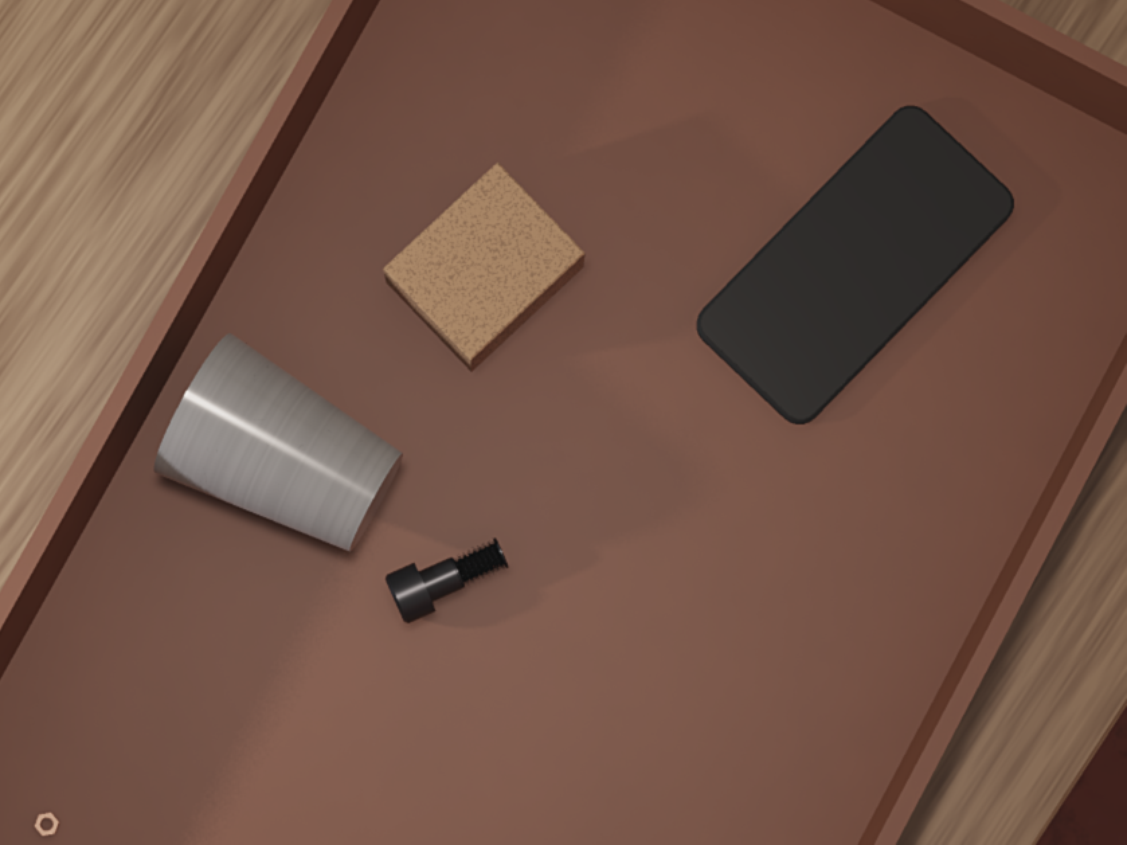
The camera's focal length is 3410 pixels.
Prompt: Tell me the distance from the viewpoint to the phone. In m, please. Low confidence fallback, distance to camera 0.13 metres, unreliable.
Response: about 1.59 metres

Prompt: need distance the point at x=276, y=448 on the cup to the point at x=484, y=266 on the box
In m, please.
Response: about 0.13 metres

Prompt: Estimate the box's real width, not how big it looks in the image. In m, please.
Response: about 0.07 metres

